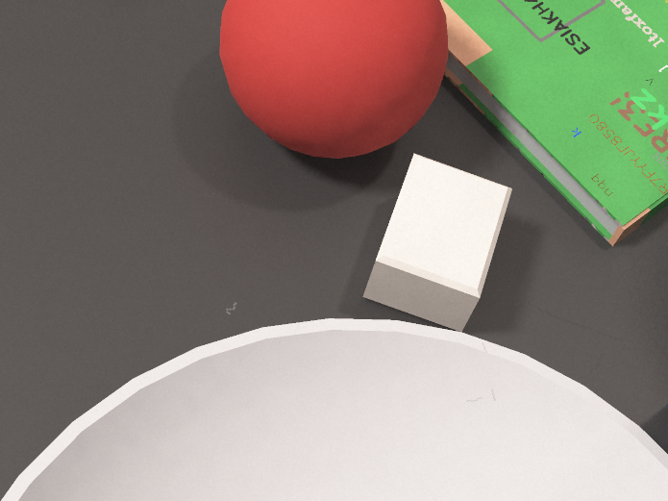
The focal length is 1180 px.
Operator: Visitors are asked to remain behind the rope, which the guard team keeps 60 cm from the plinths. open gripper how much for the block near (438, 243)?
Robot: 3 cm
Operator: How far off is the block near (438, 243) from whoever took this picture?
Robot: 31 cm
